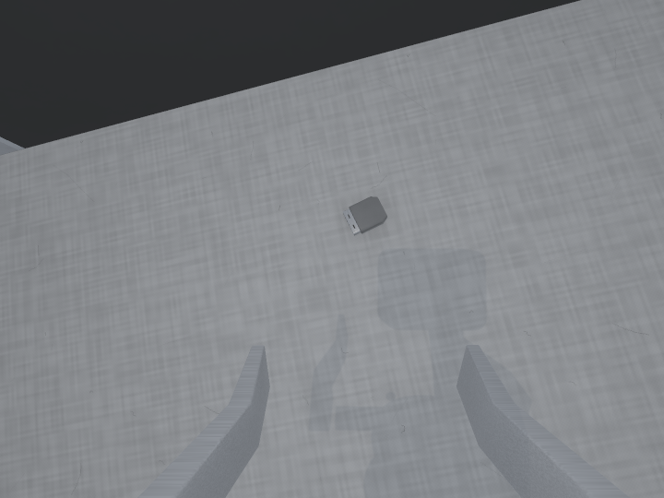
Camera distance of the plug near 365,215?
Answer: Around 340 millimetres.
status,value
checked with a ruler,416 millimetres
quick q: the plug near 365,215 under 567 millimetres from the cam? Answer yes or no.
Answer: yes
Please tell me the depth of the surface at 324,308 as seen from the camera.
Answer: It's 418 millimetres away.
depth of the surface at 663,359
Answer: 370 millimetres.
